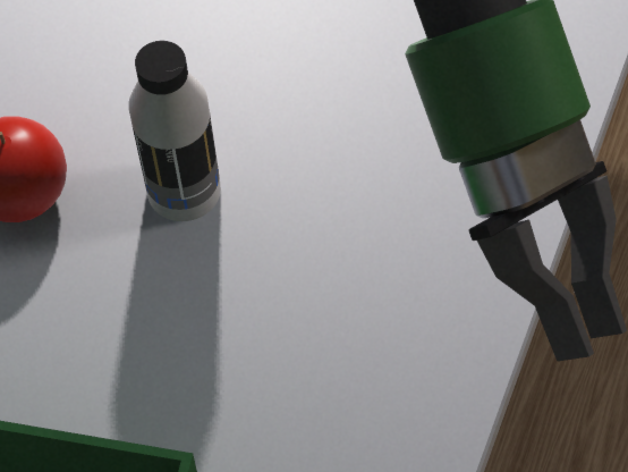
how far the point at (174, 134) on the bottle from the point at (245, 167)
Roughly 11.4 cm
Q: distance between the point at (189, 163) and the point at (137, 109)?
Roughly 5.4 cm
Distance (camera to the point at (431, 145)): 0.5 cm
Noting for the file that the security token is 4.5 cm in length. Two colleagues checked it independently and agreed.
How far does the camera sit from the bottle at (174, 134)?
Roughly 106.9 cm
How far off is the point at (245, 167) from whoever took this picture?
Roughly 117.5 cm
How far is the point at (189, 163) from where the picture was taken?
Roughly 110 cm
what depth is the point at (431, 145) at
About 117.8 cm, going by the photo. Is 0.5 cm a typo?
